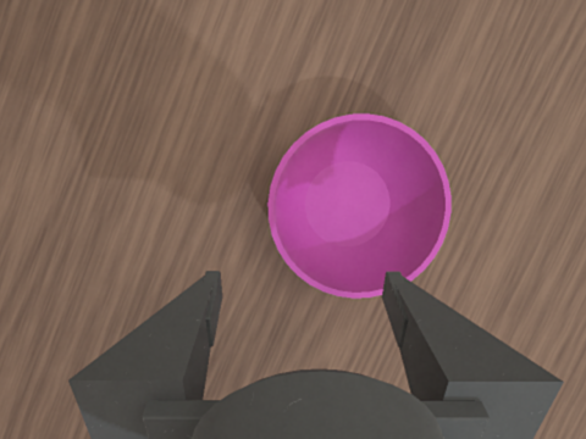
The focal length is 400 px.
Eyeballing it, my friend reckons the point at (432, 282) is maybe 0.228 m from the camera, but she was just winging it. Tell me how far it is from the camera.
Roughly 0.253 m from the viewpoint.
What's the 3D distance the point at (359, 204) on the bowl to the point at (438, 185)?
0.046 m or so.
